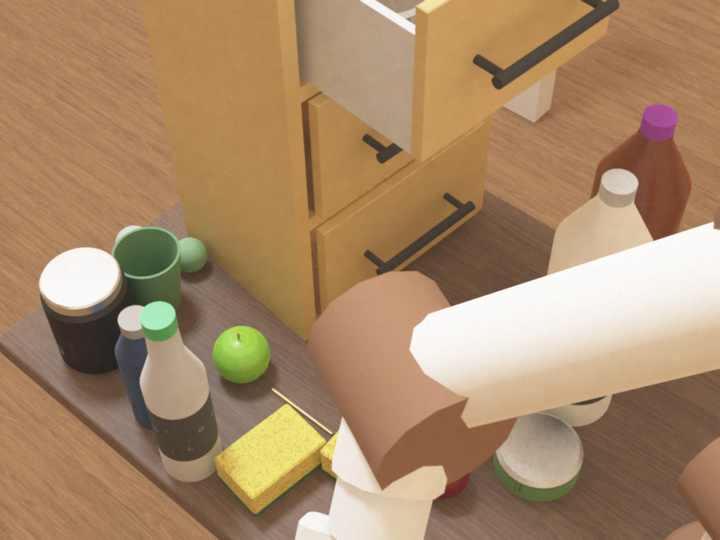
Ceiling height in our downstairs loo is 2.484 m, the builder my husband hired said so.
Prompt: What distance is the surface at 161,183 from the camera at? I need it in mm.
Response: Around 2458 mm.

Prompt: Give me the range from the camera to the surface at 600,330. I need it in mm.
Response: It's 618 mm away.

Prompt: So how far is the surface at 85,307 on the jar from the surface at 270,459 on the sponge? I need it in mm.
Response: Roughly 237 mm in a straight line.

